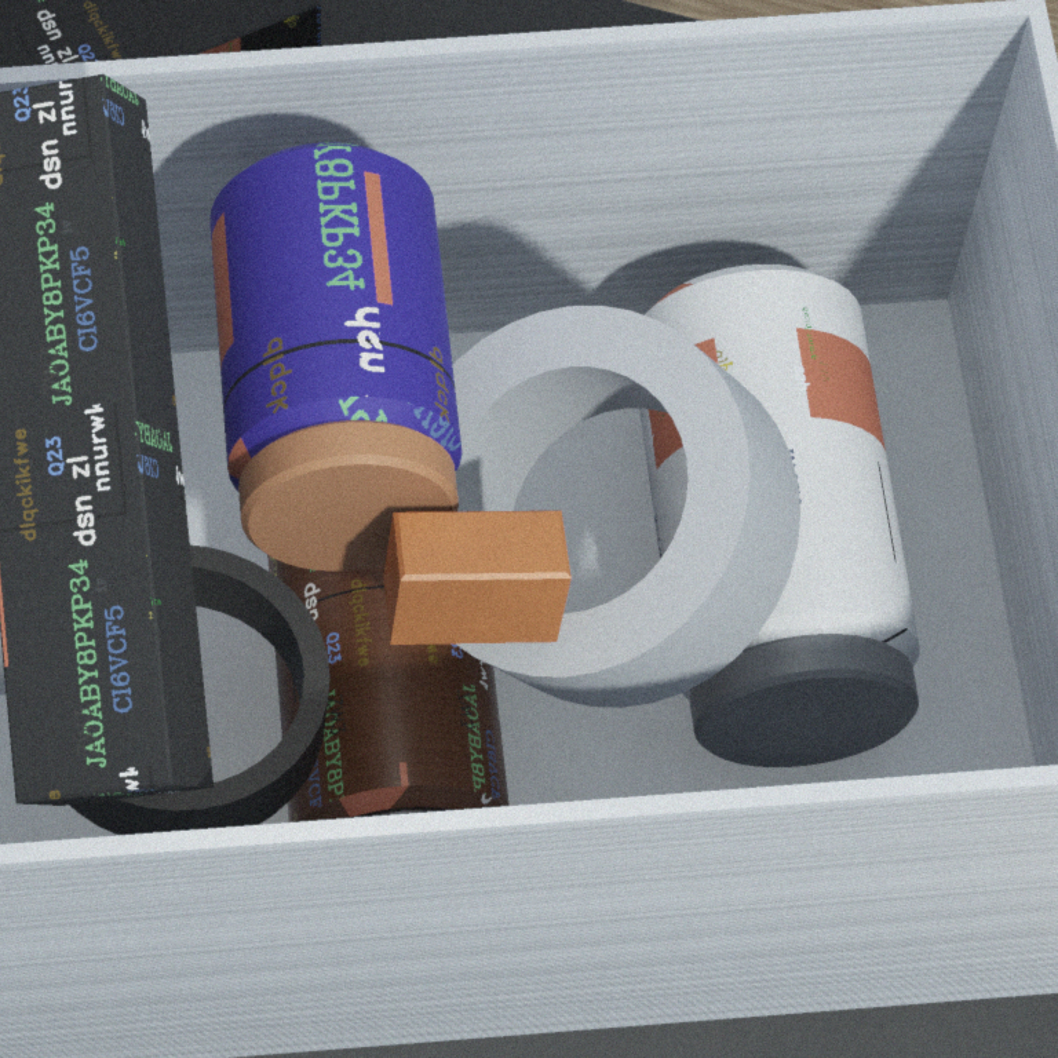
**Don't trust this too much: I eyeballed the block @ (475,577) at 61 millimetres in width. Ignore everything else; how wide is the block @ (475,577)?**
55 millimetres

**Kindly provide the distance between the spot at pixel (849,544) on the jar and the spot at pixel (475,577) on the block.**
152 millimetres

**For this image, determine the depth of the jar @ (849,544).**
1107 millimetres

